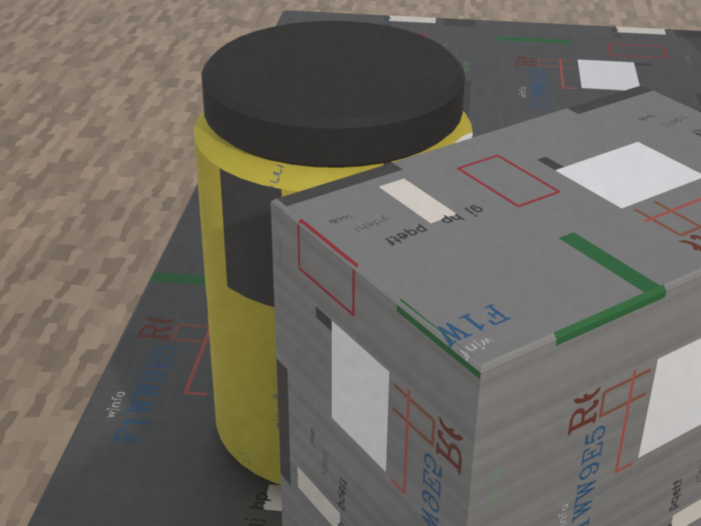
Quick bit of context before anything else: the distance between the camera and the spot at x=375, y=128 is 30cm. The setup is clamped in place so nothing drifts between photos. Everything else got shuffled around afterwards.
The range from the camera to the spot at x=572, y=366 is 17.4cm.
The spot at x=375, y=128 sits 30cm from the camera.
